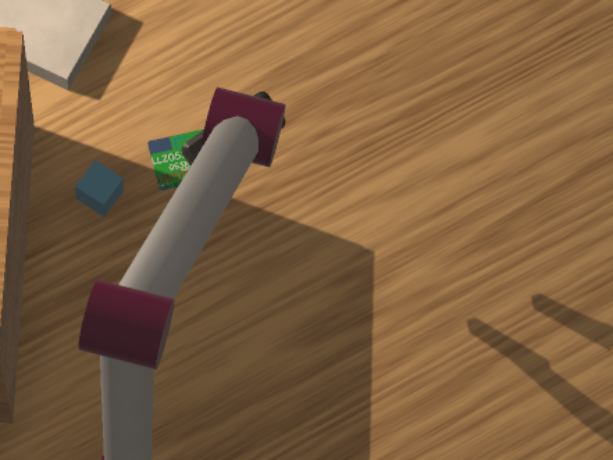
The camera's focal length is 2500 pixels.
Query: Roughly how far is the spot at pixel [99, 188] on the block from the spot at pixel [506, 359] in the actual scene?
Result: 0.43 meters
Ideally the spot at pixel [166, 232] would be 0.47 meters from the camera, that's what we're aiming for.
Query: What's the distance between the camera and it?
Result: 1.85 meters
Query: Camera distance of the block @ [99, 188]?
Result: 2.41 meters
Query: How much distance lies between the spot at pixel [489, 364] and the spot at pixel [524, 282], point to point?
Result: 0.09 meters
